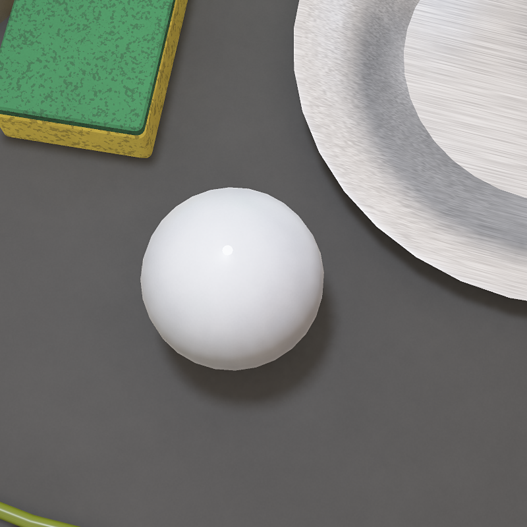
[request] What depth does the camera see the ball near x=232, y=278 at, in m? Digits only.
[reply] 0.313
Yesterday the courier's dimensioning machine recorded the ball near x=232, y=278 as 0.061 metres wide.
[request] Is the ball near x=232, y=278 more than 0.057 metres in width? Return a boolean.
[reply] True
